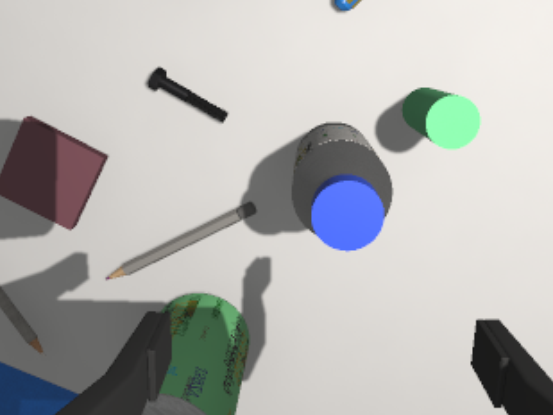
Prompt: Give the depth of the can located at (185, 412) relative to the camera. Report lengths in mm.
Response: 264

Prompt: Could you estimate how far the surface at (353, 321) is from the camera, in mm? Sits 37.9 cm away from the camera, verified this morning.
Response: 379

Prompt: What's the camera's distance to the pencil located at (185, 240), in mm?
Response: 362

